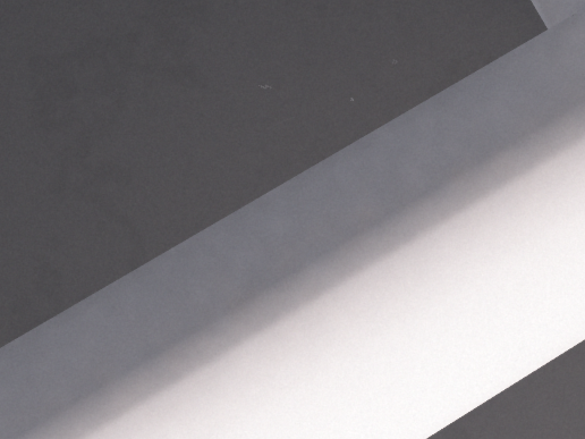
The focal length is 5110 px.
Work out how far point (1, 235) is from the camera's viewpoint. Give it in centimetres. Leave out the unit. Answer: 157
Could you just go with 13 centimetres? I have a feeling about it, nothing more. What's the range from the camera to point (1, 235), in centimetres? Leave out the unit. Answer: 157
